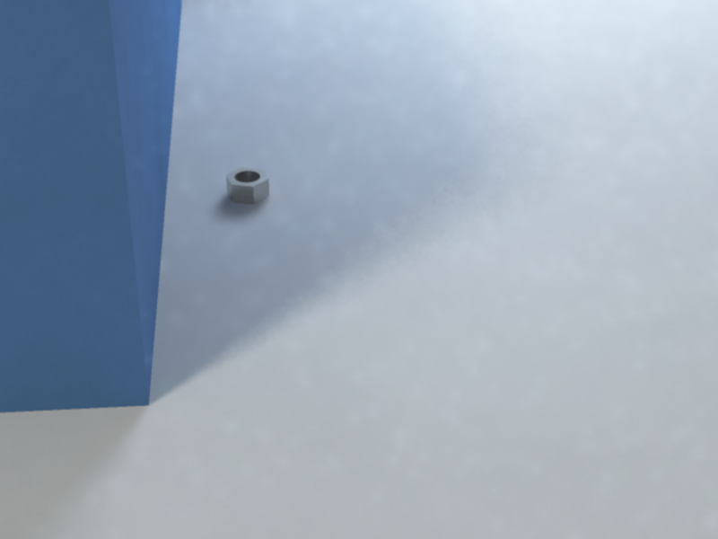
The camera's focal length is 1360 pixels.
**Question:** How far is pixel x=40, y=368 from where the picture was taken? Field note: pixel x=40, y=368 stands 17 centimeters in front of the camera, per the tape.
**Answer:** The stated value is 17 centimeters.

